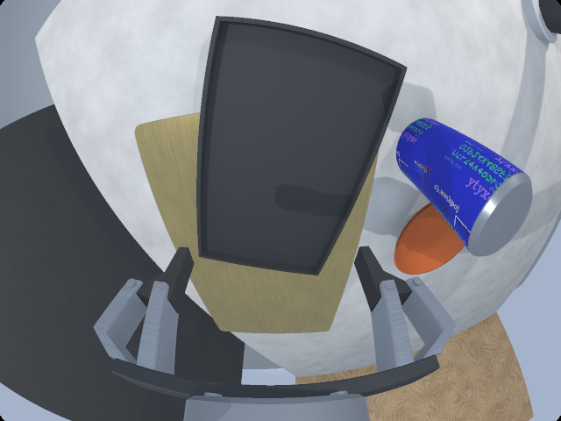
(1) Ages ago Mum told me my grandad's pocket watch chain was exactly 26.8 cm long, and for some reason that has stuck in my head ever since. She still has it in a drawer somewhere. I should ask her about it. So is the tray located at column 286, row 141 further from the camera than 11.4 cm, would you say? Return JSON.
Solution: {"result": true}
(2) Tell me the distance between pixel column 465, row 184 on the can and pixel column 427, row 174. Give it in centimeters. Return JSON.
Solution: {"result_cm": 4}
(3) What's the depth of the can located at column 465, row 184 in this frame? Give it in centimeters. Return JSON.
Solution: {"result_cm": 9.5}
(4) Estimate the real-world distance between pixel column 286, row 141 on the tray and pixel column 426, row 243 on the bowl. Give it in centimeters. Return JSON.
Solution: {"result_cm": 23.7}
